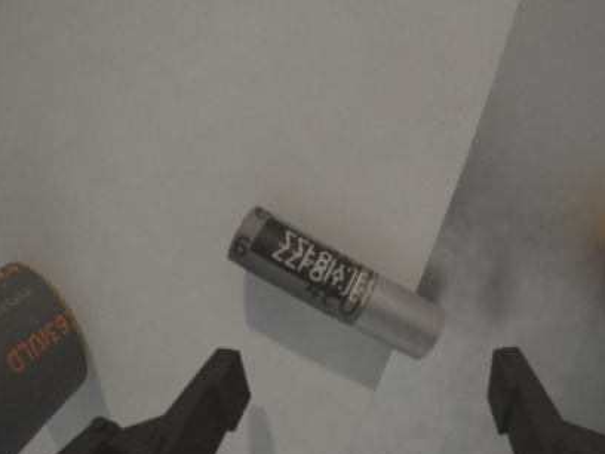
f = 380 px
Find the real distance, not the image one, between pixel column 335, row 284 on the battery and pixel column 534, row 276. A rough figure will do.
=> A straight line from pixel column 335, row 284 on the battery to pixel column 534, row 276 would be 6 cm long.
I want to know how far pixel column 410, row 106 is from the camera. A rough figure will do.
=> Relative to the camera, pixel column 410, row 106 sits at a depth of 10 cm.
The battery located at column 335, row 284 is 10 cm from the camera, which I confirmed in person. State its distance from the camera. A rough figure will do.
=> Along the camera's viewing axis, the battery located at column 335, row 284 is 10 cm out.
